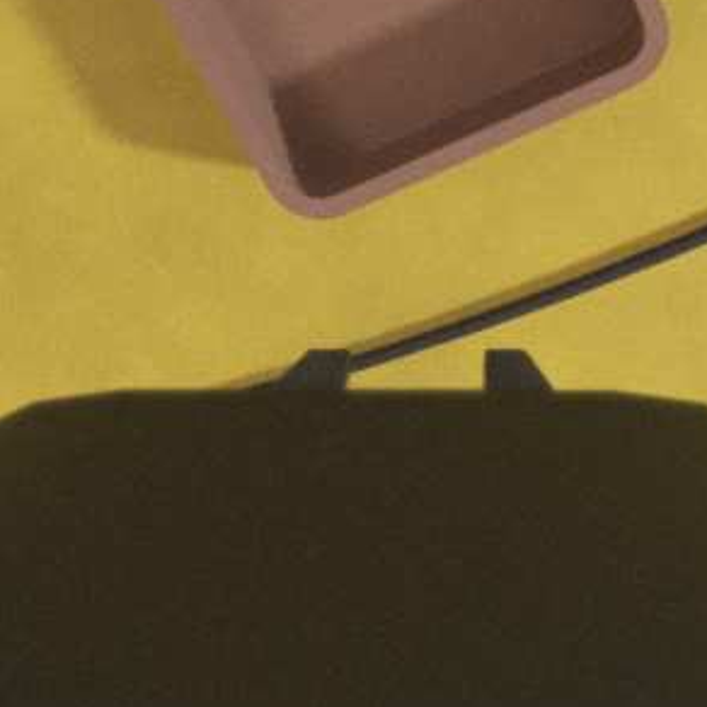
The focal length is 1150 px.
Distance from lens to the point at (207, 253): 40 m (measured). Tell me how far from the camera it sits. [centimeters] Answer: 40 m can't be right. It looks like about 39.9 cm.
